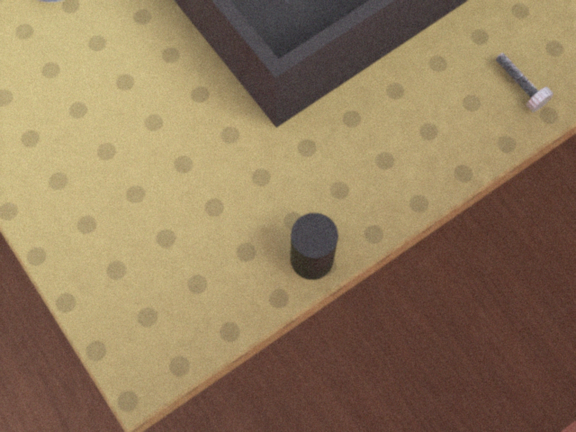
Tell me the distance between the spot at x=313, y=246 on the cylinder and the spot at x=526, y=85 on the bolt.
21 centimeters.
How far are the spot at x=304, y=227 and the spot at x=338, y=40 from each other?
13 centimeters.
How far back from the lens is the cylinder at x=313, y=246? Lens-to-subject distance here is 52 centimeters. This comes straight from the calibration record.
52 centimeters.
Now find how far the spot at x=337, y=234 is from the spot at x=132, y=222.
14 centimeters.
